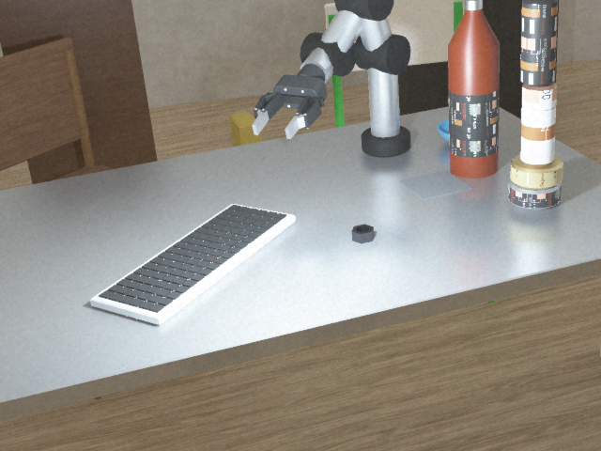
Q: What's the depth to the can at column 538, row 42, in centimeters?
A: 140cm
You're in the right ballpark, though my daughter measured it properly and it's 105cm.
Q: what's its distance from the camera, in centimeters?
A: 105cm
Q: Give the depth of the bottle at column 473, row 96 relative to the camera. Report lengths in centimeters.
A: 118cm
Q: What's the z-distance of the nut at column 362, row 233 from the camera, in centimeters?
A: 108cm
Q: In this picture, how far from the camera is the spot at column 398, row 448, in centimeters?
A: 164cm
